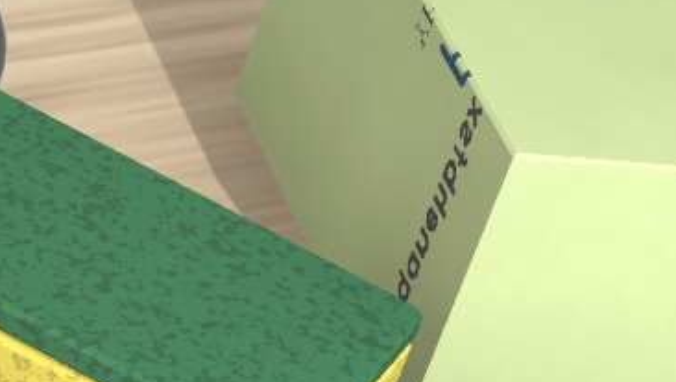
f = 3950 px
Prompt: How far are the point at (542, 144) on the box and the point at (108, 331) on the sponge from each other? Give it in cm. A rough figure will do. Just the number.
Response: 9

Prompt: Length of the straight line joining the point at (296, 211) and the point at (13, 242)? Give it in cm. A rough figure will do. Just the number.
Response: 11

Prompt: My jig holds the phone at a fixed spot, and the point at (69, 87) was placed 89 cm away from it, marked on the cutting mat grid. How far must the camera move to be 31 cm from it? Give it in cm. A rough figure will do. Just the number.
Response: 58

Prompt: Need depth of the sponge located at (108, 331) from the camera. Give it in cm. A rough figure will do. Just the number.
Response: 76

